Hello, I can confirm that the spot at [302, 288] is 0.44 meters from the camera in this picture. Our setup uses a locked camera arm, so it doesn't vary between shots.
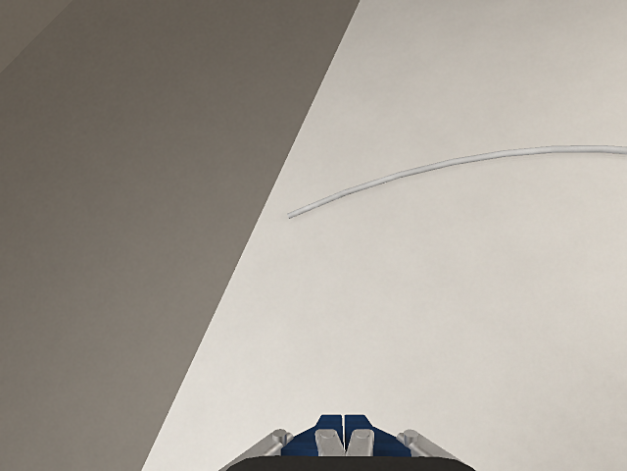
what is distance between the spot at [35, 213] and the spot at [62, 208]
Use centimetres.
22
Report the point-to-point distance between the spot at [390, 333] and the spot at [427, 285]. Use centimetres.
5.9
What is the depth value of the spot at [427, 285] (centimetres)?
39.3
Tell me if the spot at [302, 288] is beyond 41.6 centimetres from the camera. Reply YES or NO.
YES
